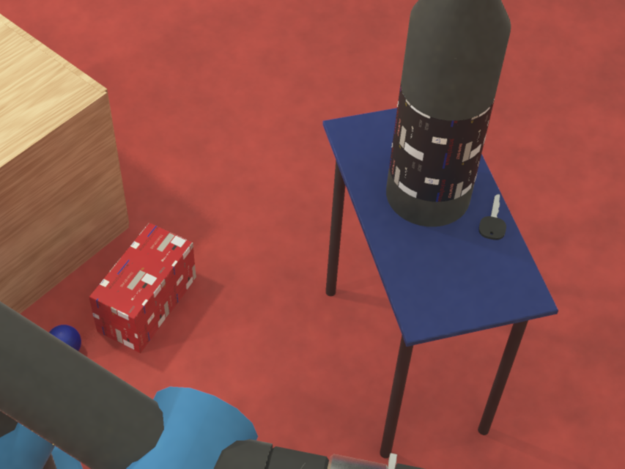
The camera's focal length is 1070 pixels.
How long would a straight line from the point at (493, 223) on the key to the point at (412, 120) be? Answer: about 16.6 cm
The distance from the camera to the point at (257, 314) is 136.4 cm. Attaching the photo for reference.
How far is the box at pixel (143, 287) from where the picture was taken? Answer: about 128.9 cm
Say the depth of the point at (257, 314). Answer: 136.4 cm
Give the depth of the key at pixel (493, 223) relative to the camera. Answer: about 108.4 cm
